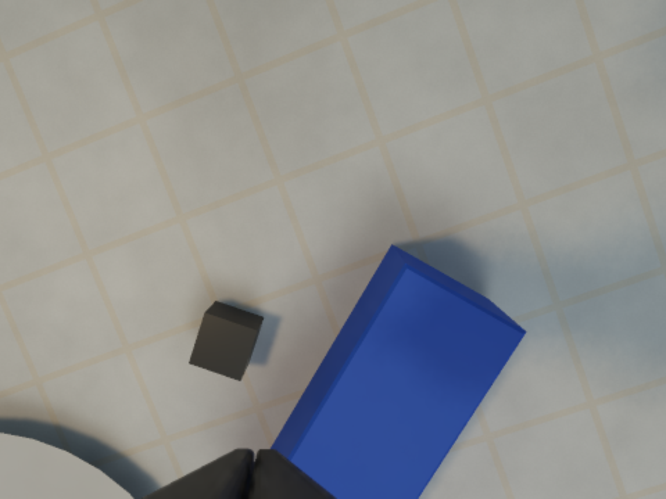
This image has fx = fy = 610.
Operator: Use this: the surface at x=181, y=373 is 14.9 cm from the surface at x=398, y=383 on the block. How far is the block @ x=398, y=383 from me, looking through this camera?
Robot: 29.1 cm.
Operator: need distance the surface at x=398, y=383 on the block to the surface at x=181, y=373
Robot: Straight line: 14.9 cm.
